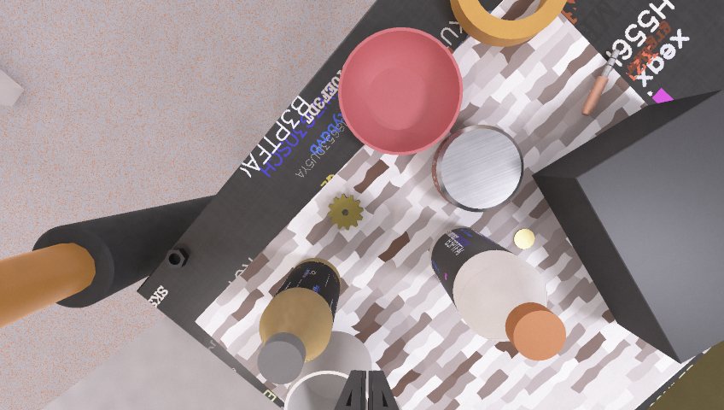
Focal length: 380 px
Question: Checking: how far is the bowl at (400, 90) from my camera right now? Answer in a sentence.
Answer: The bowl at (400, 90) sits about 38.8 centimetres away.

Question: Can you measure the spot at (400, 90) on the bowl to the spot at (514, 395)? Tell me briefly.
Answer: Roughly 35.8 centimetres in a straight line.

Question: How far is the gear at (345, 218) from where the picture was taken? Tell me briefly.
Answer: Around 39.7 centimetres.

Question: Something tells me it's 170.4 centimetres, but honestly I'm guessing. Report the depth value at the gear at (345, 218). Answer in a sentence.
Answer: Its depth is about 39.7 centimetres.

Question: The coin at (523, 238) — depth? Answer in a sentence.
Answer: Its depth is about 40.5 centimetres.

